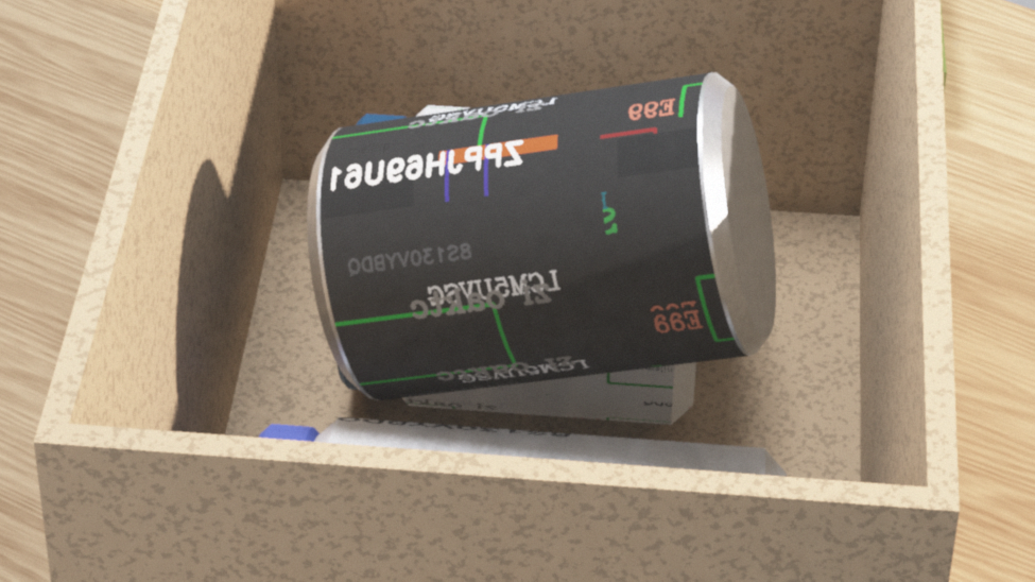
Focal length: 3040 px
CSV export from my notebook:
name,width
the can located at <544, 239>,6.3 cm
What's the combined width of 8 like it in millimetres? 504 mm.
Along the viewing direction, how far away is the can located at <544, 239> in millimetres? 664 mm.
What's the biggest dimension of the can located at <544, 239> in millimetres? 107 mm.
